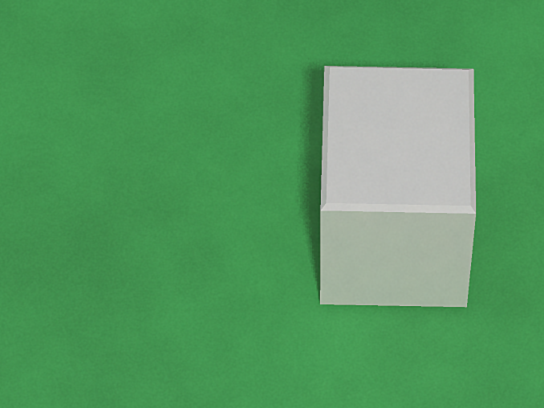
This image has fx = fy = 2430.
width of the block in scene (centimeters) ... 4
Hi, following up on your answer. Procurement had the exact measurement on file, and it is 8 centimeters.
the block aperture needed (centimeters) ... 8
